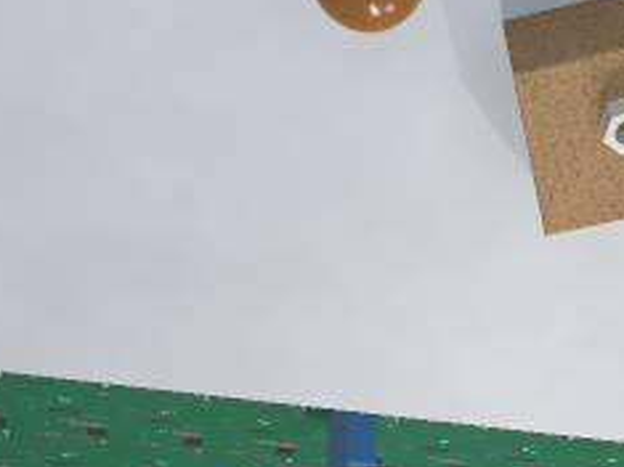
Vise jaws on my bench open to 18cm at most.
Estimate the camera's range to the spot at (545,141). 36.7cm
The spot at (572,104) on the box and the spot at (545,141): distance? 1.9cm
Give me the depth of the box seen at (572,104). 35.4cm
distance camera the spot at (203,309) 49.9cm
